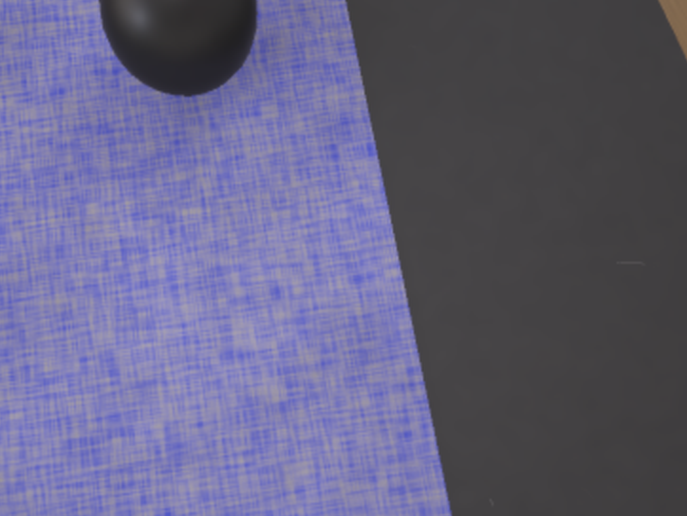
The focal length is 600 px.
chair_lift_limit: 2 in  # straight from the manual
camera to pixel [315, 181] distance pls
~10.6 in
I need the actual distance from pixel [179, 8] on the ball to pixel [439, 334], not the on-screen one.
~6.3 in
